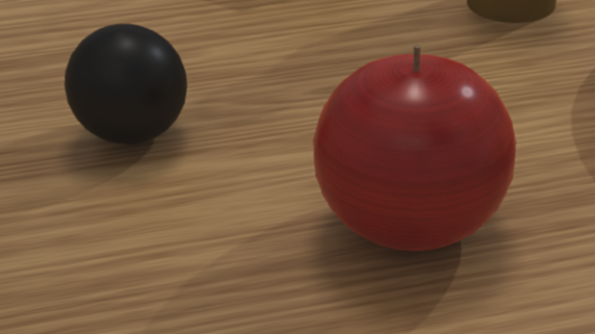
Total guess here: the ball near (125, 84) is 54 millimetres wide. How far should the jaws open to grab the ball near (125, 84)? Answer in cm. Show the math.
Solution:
Depth ≈ 47.4 cm
Edges: (65, 83), (186, 83)
Apparent size = 186 − 65 = 121 px
Focal length ≈ 1030 px
Physical size = depth × apparent size / focal length = 47.4 × 121 / 1030 = 5.6 cm
